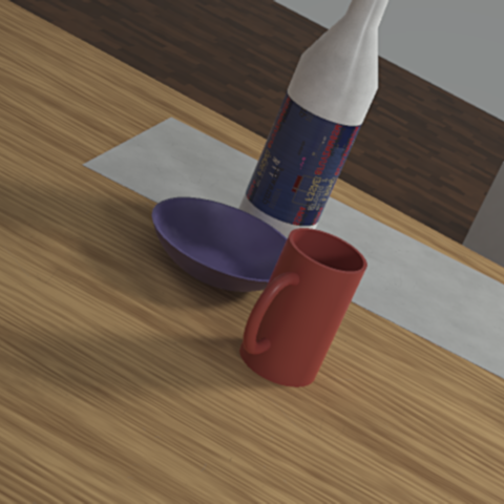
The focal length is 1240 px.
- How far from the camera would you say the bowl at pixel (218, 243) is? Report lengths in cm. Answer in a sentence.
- The z-distance from the camera to the bowl at pixel (218, 243) is 115.4 centimetres.
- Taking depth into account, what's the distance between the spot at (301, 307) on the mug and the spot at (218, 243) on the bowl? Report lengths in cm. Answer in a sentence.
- A string stretched from the spot at (301, 307) on the mug to the spot at (218, 243) on the bowl would measure 21.8 centimetres.
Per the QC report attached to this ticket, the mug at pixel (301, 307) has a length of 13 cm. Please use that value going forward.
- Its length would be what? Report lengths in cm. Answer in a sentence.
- The overall length of the mug at pixel (301, 307) works out to 13 centimetres.
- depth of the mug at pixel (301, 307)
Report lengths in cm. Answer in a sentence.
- In camera coordinates, the mug at pixel (301, 307) has a depth of 98.2 centimetres.
